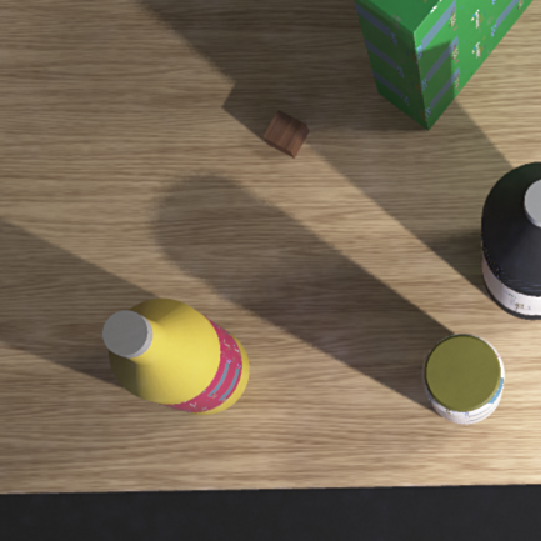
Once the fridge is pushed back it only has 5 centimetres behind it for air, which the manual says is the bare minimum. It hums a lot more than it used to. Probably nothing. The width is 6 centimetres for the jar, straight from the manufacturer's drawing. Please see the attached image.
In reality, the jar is 6 centimetres wide.
